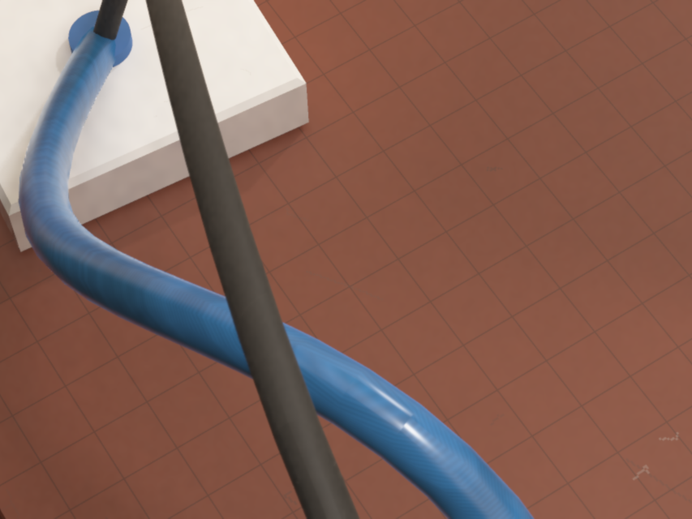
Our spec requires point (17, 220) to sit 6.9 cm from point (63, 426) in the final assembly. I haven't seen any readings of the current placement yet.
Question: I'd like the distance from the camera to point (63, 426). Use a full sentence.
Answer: The depth at point (63, 426) is 57.7 cm.

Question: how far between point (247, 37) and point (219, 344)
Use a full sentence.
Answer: Going straight from point (247, 37) to point (219, 344) covers 24.1 cm.

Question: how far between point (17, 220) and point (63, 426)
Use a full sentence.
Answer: The vector from point (17, 220) to point (63, 426) has a length of 6.5 cm.

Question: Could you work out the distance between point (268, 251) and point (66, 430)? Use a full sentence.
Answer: The distance from point (268, 251) to point (66, 430) is 8.4 cm.

